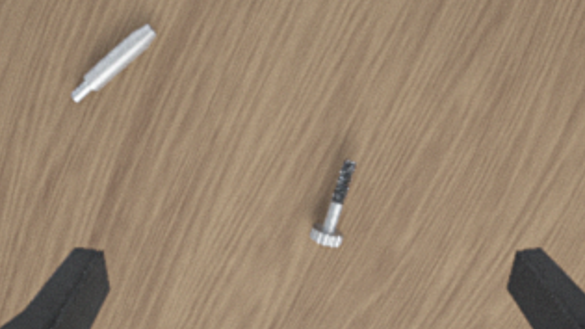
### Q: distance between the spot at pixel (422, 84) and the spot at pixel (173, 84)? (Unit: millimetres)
106 mm

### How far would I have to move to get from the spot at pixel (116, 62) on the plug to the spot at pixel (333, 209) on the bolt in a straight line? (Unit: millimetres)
109 mm

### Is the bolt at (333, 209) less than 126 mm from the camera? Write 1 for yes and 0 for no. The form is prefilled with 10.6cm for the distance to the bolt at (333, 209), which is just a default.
0

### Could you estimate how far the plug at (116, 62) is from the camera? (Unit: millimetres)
191 mm

